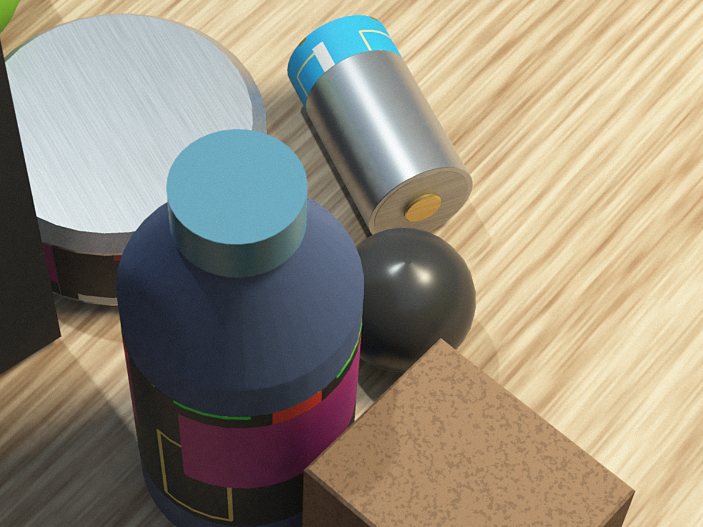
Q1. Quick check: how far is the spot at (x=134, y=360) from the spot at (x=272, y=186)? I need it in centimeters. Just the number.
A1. 6.1

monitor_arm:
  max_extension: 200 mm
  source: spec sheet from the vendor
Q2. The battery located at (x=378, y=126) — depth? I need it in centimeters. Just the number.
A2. 50.6

